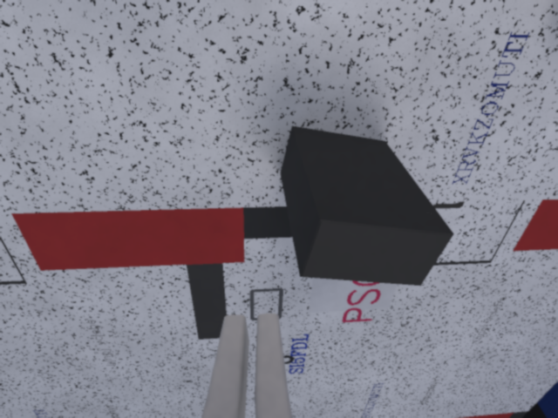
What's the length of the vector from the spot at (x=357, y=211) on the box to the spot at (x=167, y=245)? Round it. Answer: Measured point to point, the spot at (x=357, y=211) on the box and the spot at (x=167, y=245) are 17 centimeters apart.
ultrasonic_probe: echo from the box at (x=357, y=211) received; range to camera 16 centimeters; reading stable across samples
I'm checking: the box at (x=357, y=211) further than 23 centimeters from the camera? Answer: No.
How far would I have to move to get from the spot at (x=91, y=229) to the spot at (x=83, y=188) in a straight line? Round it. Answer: In the real scene, the spot at (x=91, y=229) and the spot at (x=83, y=188) are separated by 4 centimeters, point to point.
